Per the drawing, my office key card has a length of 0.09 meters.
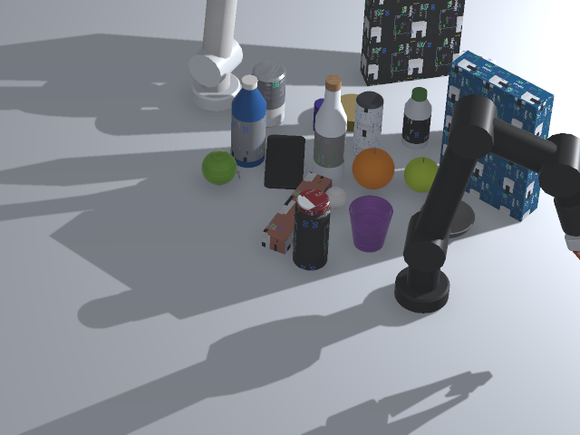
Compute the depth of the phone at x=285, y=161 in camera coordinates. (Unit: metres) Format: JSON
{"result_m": 4.03}
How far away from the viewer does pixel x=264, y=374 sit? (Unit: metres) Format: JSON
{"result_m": 3.63}
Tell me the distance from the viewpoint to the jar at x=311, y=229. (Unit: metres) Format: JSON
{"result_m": 3.75}
